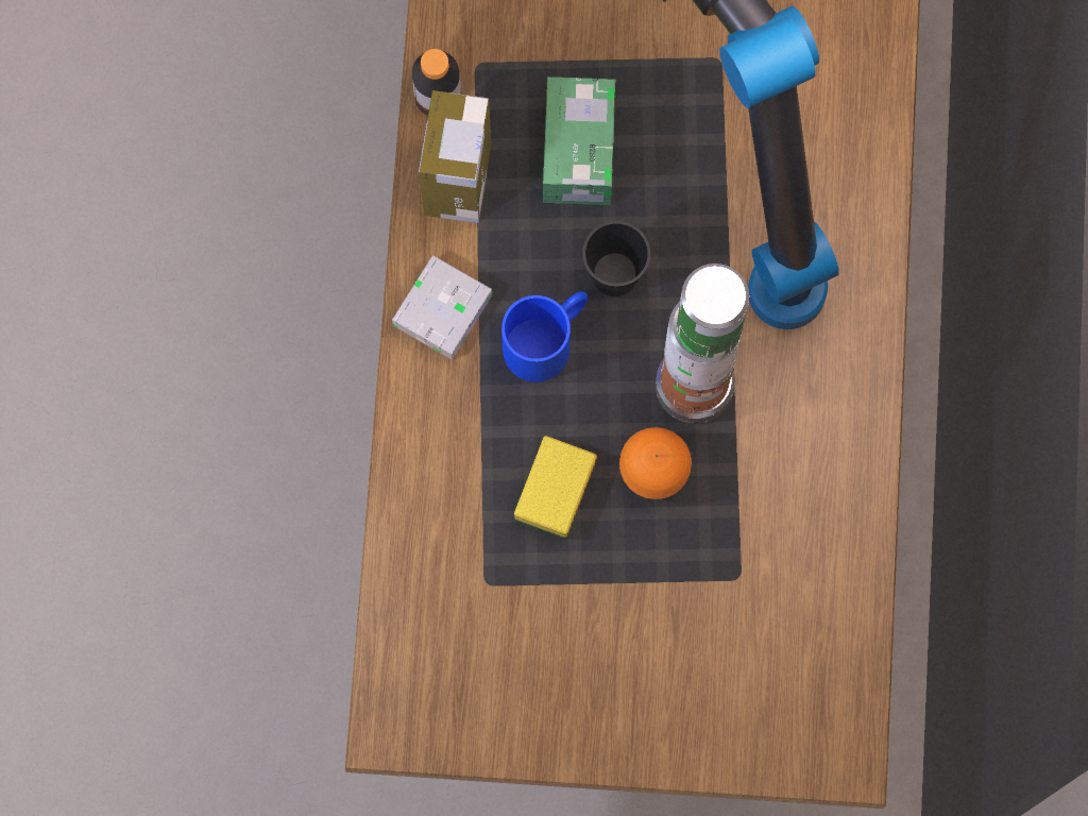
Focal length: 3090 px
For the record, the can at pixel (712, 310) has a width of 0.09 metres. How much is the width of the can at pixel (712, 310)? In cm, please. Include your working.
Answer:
Physical size ≈ 9.0 cm (your figure)
No estimate is needed, so the answer is 9.0 cm.
